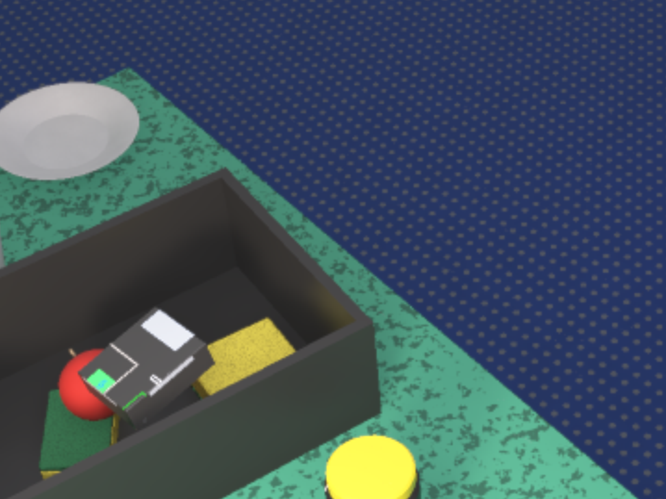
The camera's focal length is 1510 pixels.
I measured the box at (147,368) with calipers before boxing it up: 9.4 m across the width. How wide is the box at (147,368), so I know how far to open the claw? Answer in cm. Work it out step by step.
9.4 m can't be right, so I'll go by the picture.
Depth: about 128.6 cm
Edges: (104, 404), (188, 331)
Size in pixels = sqrt((188 - 104)^2 + (404 - 331)^2) = 111 px
Physical size = depth * size in pixels / focal length = 128.6 * 111 / 1510 = 9.5 cm
